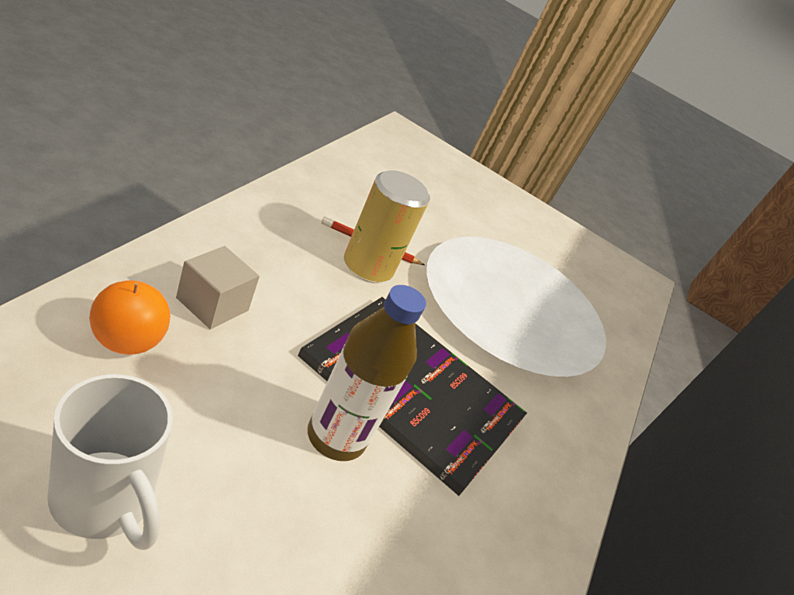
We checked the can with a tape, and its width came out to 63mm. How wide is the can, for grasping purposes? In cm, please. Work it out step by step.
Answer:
Real size = 6.3 cm (given)
There's nothing to calculate: the width is 6.3 cm.
